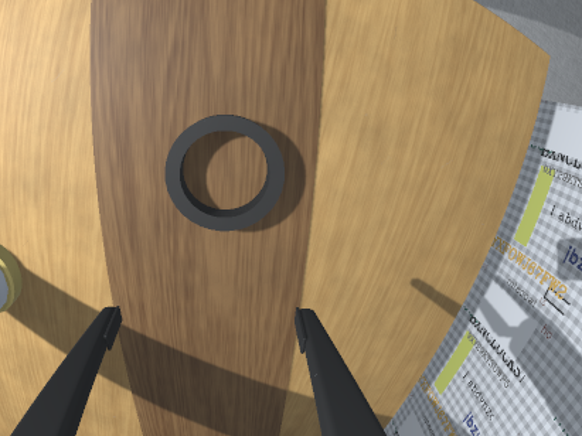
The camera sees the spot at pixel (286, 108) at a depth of 30.7 centimetres.
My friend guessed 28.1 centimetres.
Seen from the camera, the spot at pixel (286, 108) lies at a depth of 30.7 centimetres.
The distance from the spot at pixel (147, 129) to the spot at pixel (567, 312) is 59.1 centimetres.
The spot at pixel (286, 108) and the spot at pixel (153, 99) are 11.7 centimetres apart.
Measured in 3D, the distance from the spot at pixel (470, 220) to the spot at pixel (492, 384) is 33.9 centimetres.
